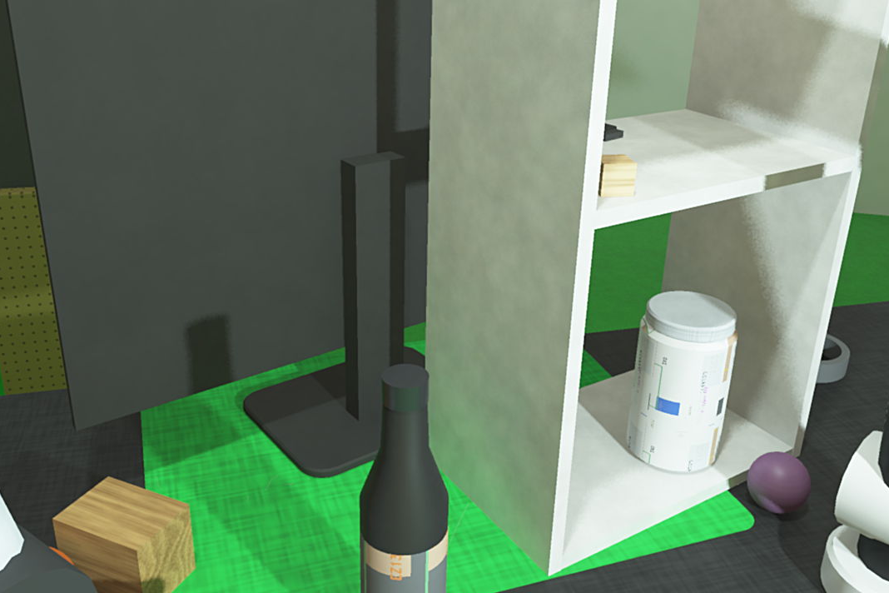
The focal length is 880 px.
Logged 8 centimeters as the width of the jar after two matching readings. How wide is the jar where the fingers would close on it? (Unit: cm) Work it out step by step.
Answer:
Real size ≈ 8.0 cm (from the question)
No estimate is needed, so the answer is 8.0 cm.
